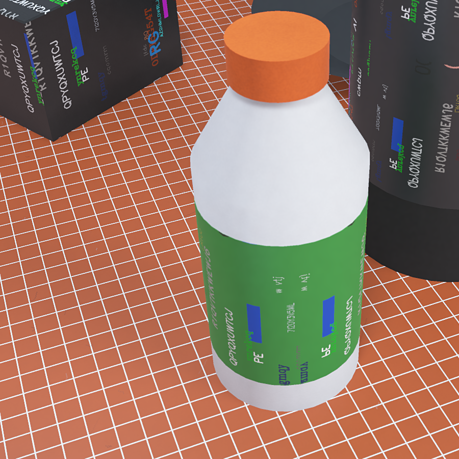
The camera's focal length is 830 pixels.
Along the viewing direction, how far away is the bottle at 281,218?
Approx. 24.1 cm.
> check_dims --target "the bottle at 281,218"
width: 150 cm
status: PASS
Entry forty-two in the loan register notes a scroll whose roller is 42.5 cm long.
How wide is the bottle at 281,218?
That 150 cm doesn't fit this picture. I'd estimate 5.4 cm.
